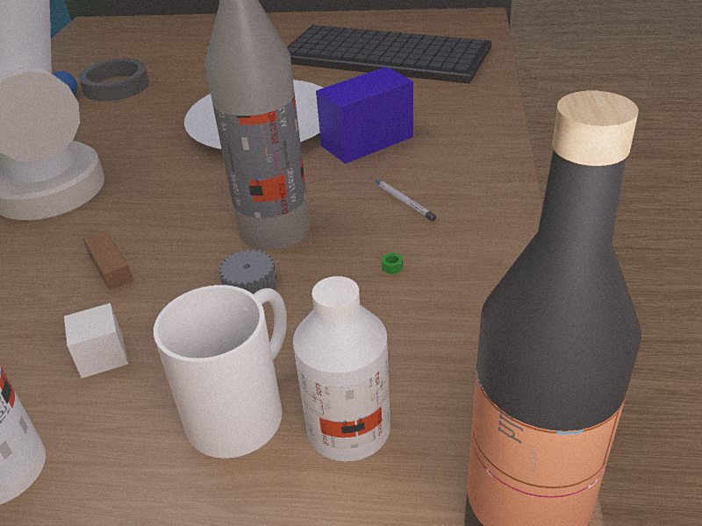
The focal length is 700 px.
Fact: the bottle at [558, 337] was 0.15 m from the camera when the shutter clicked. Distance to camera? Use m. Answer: The depth is 0.15 m.
